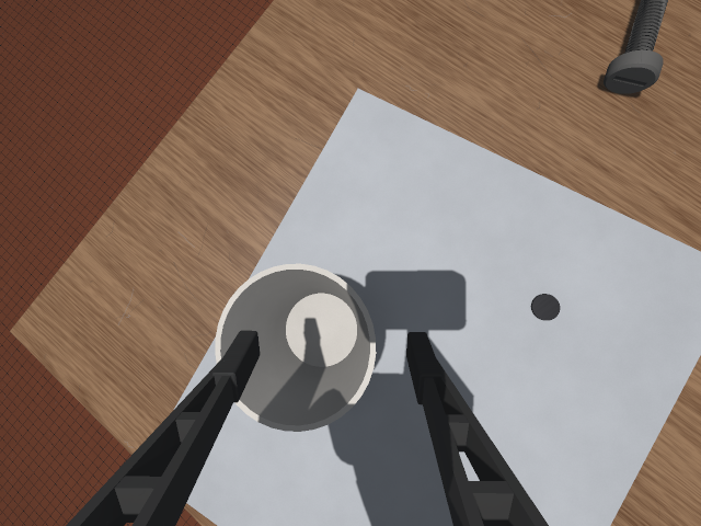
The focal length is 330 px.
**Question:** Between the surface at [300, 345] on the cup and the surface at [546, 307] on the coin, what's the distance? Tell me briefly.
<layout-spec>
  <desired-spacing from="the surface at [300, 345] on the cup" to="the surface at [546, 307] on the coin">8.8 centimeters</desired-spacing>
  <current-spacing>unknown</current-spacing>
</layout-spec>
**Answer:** About 17.9 centimeters.

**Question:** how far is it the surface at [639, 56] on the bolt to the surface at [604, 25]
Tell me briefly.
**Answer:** Just about 5.5 centimeters.

